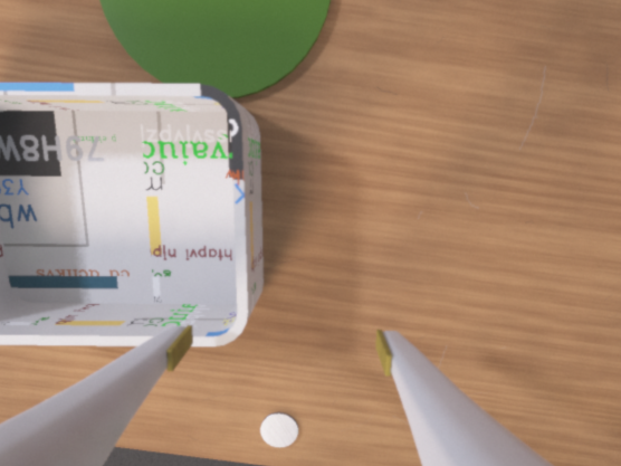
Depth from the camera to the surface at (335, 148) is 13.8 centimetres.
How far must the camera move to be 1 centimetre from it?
12.8 centimetres
